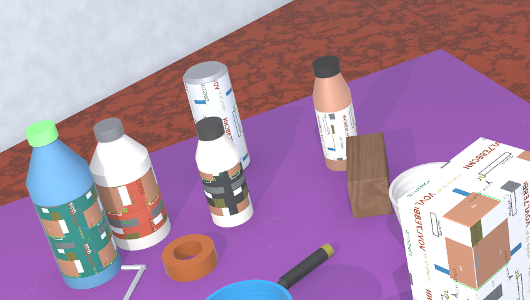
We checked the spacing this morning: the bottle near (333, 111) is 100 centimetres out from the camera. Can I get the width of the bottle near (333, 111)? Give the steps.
Depth = 100.0 cm, as given
Opposite edges: (316, 116), (353, 110)
Span in pixels = sqrt((353 - 316)**2 + (116 - 110)**2) = 37 px
Focal length ~ 900 px
Actual span = depth * span in pixels / focal length = 100.0 * 37 / 900 = 4.1 cm
